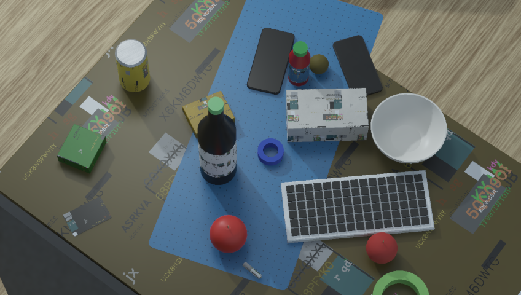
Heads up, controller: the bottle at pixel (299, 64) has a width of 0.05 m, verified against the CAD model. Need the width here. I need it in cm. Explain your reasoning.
True size = 5.0 cm (given)
There's nothing to calculate: the width is 5.0 cm.
